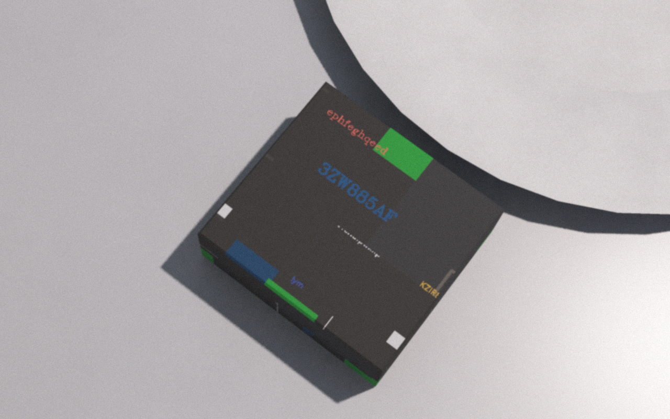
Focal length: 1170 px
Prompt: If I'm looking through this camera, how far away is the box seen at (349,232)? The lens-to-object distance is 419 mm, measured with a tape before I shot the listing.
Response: The z-distance from the camera to the box seen at (349,232) is 419 mm.

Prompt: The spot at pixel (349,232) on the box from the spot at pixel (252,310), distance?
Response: The 3D distance between the spot at pixel (349,232) on the box and the spot at pixel (252,310) comes to 51 mm.

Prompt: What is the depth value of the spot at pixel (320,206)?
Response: The distance between the lens and the spot at pixel (320,206) is 421 mm.

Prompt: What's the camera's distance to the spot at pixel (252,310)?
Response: The spot at pixel (252,310) has a depth from the camera of 439 mm.

